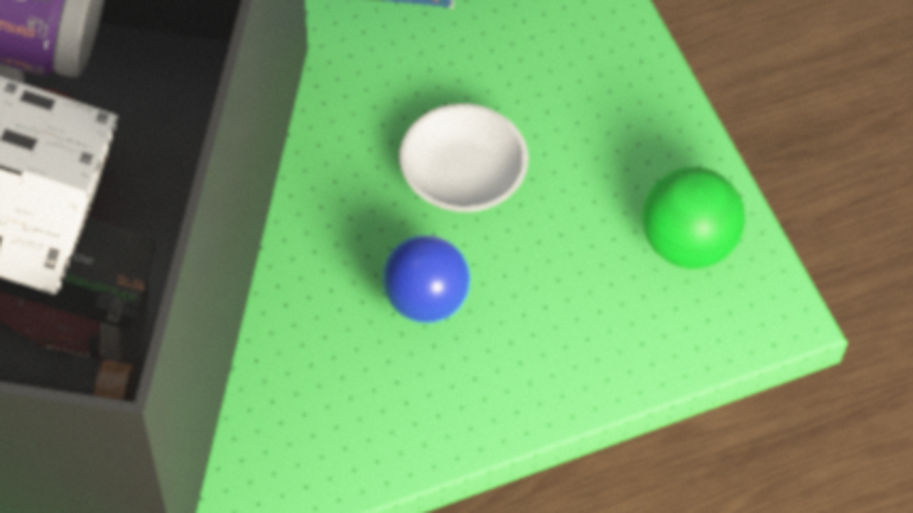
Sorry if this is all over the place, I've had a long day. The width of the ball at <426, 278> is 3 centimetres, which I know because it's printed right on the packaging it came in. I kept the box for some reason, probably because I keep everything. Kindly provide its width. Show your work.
True span = 3.0 cm (from the question)
Answer: 3.0 cm
